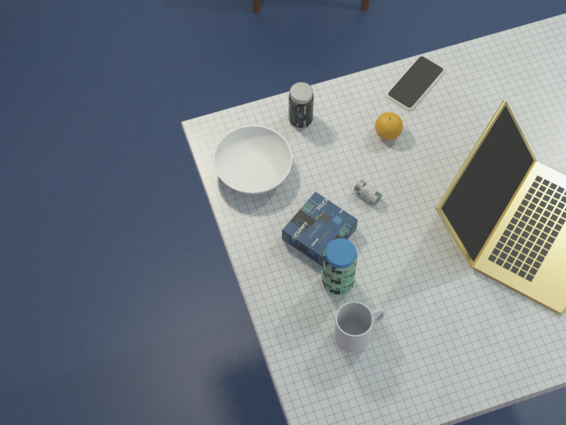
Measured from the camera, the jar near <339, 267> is 8.5 feet away.
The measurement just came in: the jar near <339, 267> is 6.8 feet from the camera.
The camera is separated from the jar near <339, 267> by 6.8 feet.
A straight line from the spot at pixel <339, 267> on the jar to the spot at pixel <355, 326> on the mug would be 0.4 feet long.
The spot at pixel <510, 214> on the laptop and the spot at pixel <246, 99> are 3.8 feet apart.
